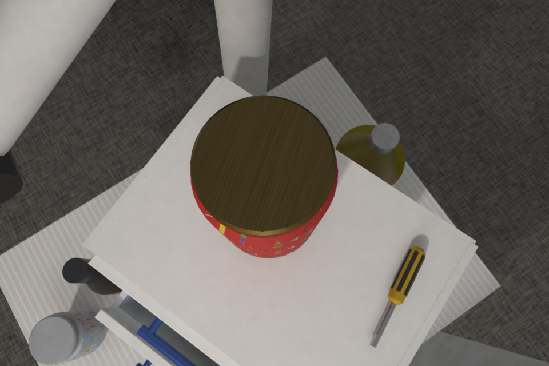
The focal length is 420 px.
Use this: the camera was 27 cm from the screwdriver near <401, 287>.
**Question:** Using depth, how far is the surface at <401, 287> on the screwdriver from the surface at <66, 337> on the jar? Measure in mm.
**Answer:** about 381mm

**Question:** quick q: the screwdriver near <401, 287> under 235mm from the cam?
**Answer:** no

